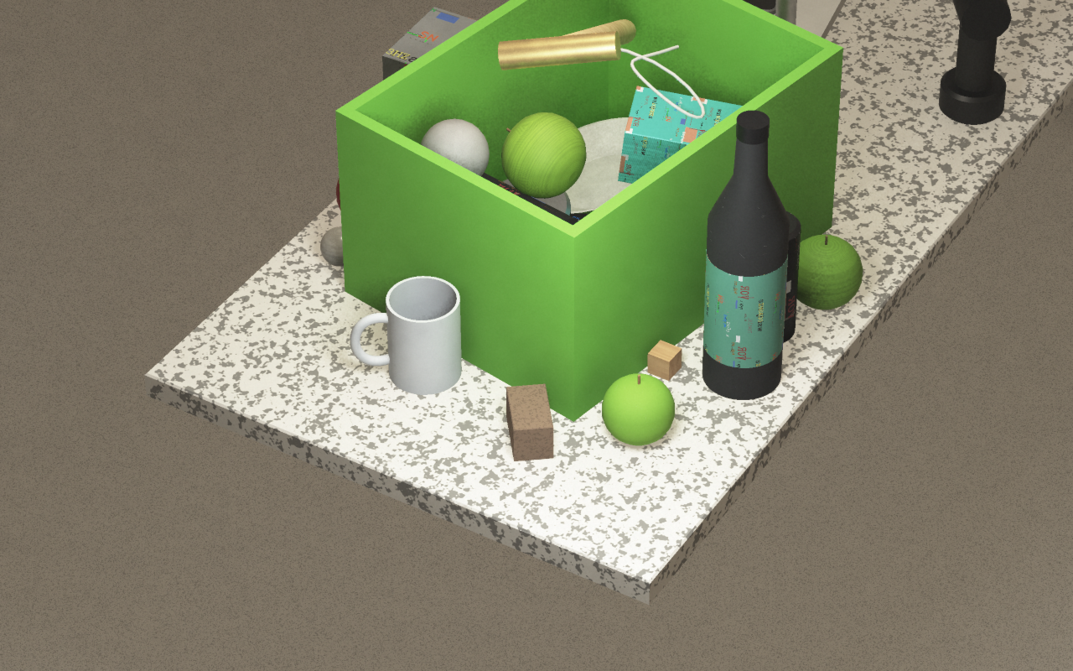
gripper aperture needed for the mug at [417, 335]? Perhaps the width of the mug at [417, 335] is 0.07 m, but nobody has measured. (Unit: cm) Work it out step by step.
Depth ≈ 317.2 cm
Edge pixels: (349, 337), (460, 334)
Apparent size = √((460 - 349)² + (337 - 334)²) = 111 px
Focal length ≈ 3350 px
Actual size = depth · apparent size / focal length = 317.2 · 111 / 3350 = 10.5 cm
